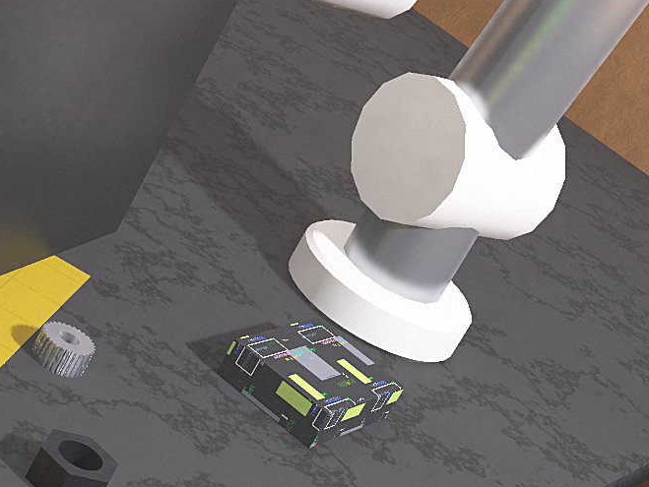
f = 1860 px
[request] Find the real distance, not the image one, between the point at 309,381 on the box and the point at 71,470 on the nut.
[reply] My estimate is 246 mm.
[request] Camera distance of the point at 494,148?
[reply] The depth is 1282 mm.
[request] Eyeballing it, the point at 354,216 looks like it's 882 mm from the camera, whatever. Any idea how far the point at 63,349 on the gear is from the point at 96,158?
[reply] It comes to 152 mm.
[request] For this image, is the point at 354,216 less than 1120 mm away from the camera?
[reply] nope
